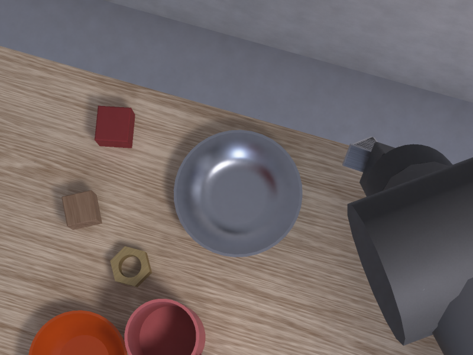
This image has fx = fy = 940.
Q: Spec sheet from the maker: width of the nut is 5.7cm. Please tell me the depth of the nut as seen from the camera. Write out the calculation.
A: Real span = 5.7 cm, as given
Edges: (116, 281), (145, 252)
Span in the image = √((145 - 116)² + (281 - 252)²) = 41 px
Distance from the camera = focal length × real span / span in the image = 940 × 5.7 / 41 = 130.7 cm
